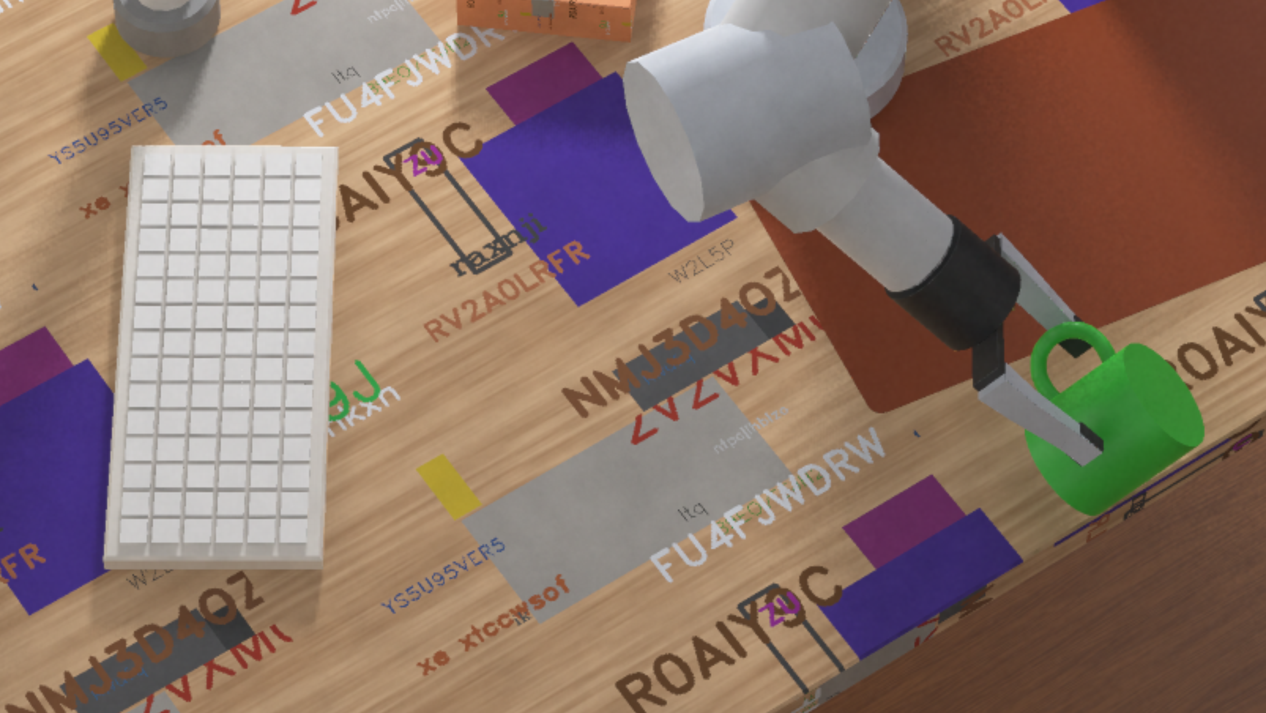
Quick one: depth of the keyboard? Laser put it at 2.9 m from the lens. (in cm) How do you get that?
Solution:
Depth ~ 290.0 cm (from the question)
No estimate is needed, so the answer is 290.0 cm.
